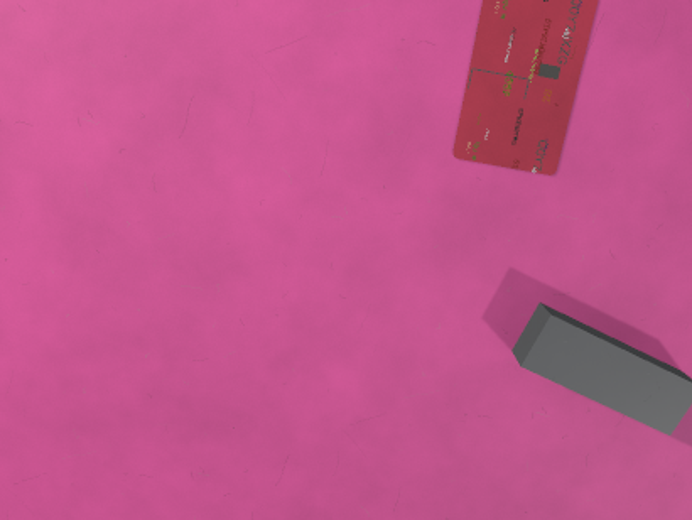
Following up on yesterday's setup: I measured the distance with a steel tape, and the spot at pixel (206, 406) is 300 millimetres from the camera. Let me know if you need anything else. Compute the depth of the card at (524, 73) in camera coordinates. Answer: 256 millimetres.
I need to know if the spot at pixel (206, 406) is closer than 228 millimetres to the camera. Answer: No.
